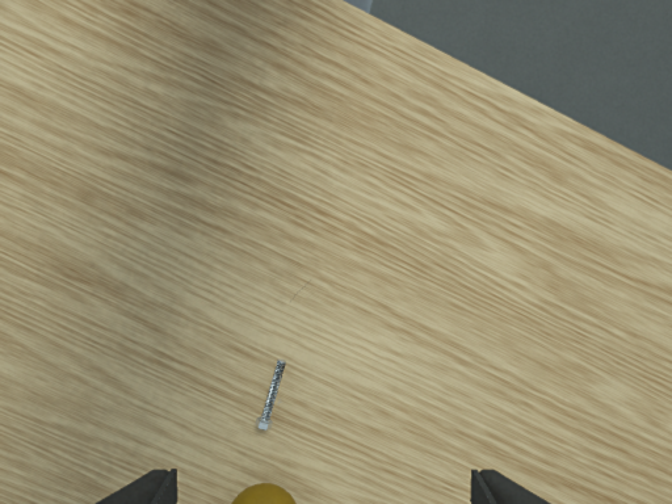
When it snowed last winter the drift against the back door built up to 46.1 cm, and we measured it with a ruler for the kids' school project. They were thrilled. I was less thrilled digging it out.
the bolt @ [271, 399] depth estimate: 26.6 cm
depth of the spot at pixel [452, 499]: 28 cm
